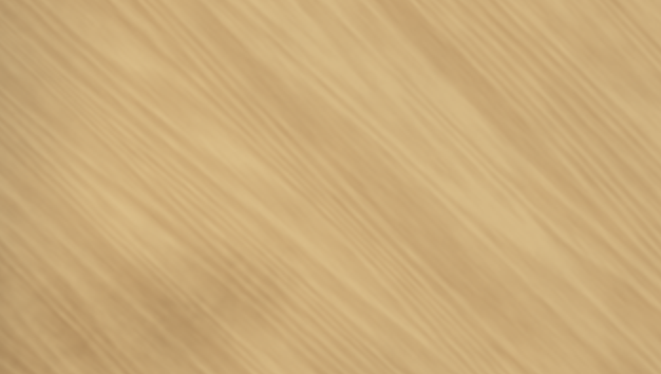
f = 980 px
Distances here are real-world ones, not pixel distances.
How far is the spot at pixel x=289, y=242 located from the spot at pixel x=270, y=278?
1.1 centimetres
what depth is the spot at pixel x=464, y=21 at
23.5 centimetres
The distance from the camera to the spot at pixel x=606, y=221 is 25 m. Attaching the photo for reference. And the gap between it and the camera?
I think there's been a mix-up: it looks like 25 centimetres, not 25 m.
